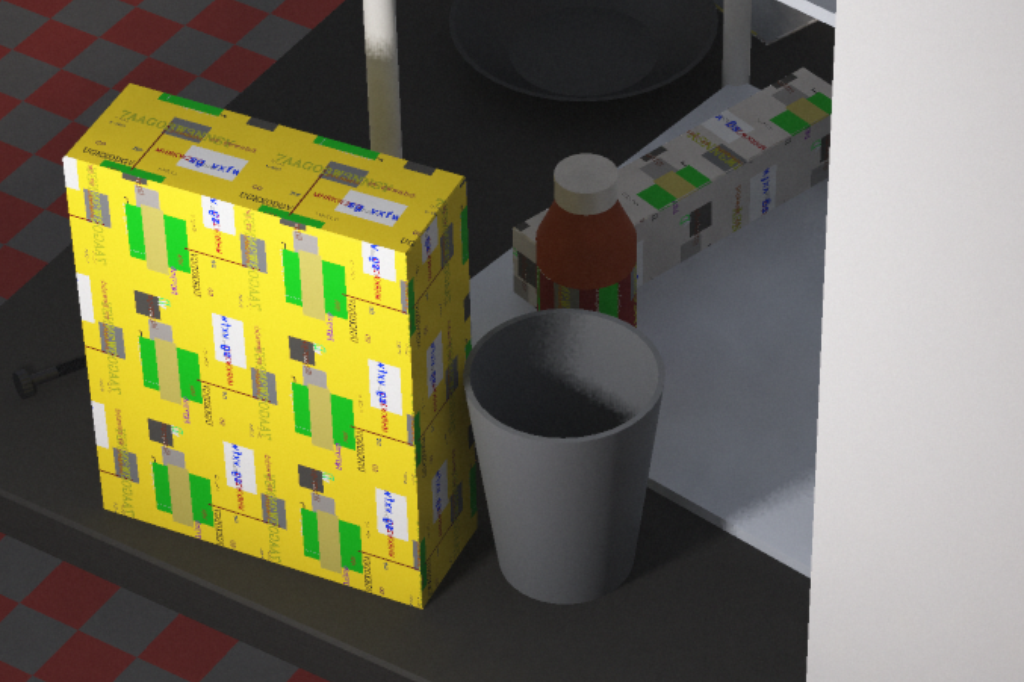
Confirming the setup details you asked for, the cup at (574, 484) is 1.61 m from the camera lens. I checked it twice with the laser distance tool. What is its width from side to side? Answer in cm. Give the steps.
Distance from the camera = 161.0 cm (from the question)
Edge pixels: (474, 440), (648, 469)
Apparent size = √((648 - 474)² + (469 - 440)²) = 176 px
Focal length ≈ 3830 px
Actual size = distance from the camera × apparent size / focal length = 161.0 × 176 / 3830 = 7.4 cm
